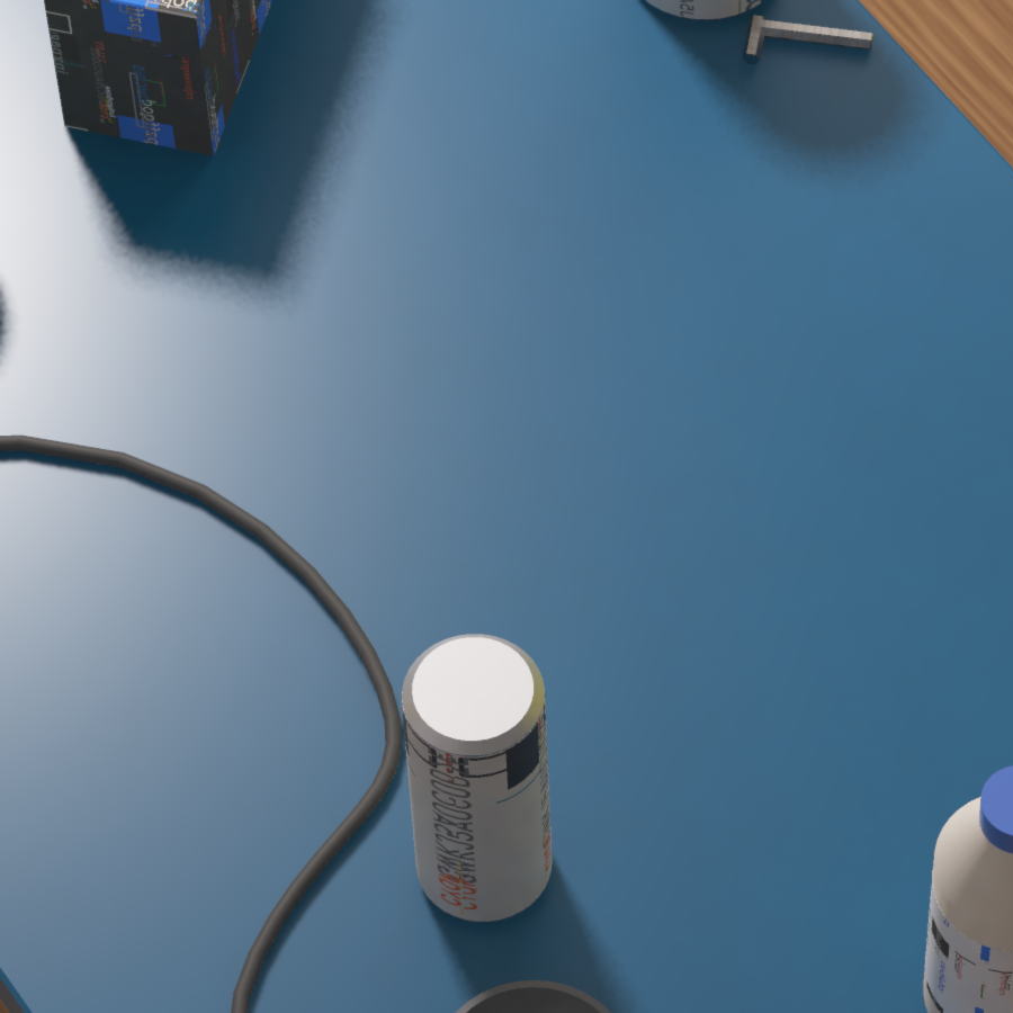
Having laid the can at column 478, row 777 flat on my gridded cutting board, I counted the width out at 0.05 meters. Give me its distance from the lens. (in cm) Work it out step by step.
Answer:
Actual span ~ 5.0 cm, as given
Endpoints: (408, 784), (547, 772)
Span in pixels = sqrt((547 - 408)**2 + (784 - 772)**2) = 140 px
Focal length ~ 5030 px
Distance = focal length * actual span / span in pixels = 5030 * 5.0 / 140 = 179.6 cm
